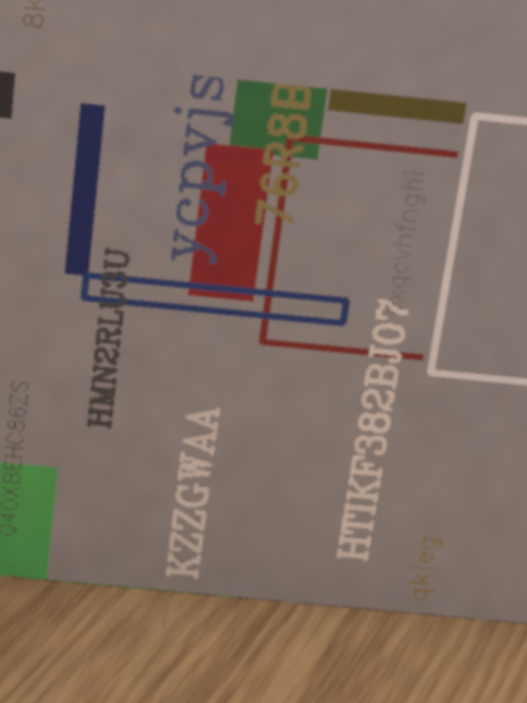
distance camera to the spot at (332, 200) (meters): 0.417
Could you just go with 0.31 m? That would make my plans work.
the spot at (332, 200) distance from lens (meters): 0.417
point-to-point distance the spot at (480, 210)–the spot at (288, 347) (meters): 0.043
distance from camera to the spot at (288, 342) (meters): 0.43
